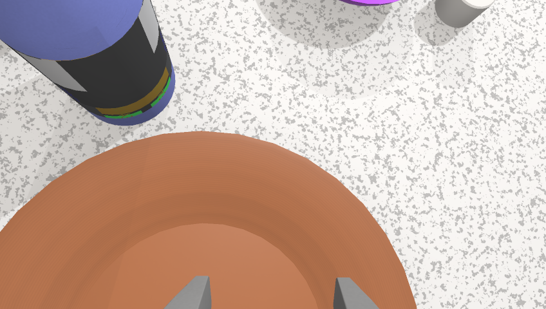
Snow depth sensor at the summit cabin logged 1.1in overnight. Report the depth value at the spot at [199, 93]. 8.5in
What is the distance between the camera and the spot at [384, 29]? 9.4in
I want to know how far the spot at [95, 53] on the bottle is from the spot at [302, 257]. 5.5in
